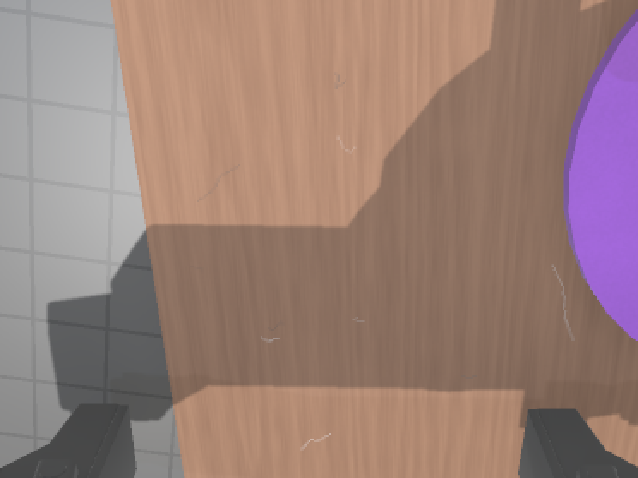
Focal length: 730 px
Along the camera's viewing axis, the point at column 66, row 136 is 5.7 inches out.
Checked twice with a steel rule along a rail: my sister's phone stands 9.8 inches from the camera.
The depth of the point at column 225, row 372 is 6.5 inches.
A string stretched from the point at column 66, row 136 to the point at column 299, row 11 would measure 2 inches.
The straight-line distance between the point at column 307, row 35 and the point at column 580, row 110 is 2.1 inches.
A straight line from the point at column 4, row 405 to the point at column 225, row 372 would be 2.1 inches long.
